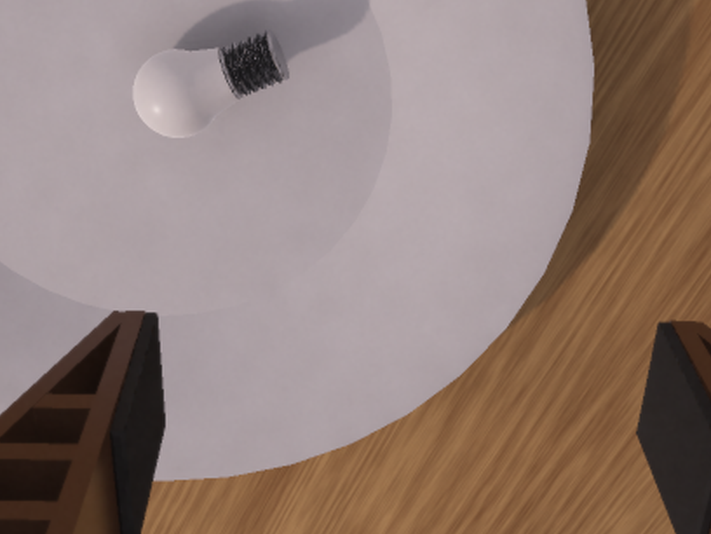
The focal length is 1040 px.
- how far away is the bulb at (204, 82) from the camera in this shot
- 222 mm
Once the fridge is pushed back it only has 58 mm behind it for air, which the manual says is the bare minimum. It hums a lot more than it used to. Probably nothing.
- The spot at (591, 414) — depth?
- 298 mm
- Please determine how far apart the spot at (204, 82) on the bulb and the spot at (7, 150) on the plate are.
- 57 mm
